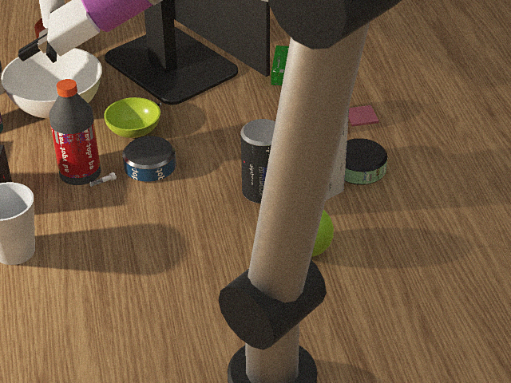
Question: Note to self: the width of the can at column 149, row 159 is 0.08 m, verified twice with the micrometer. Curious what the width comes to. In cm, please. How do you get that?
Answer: Physical span = 8.0 cm (as stated)
So the width is 8.0 cm.
